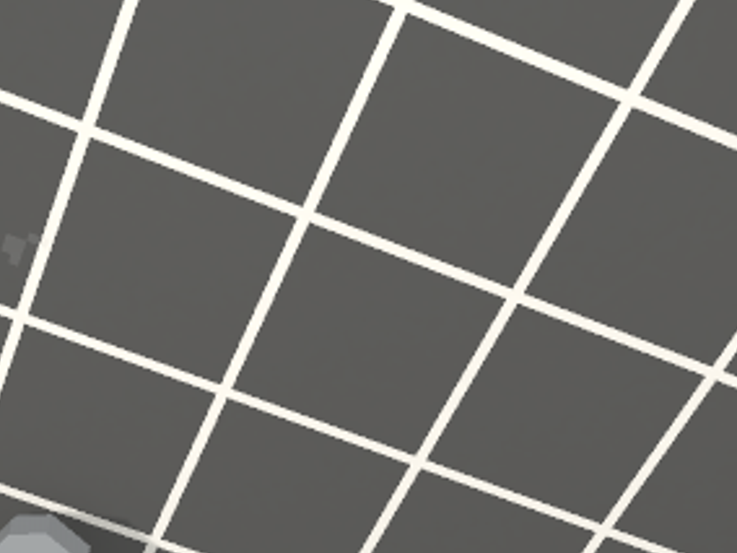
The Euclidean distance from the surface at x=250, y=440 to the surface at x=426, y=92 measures 3 cm.
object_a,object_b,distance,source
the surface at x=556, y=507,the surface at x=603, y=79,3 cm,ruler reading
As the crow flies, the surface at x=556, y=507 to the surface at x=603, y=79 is 3 cm.
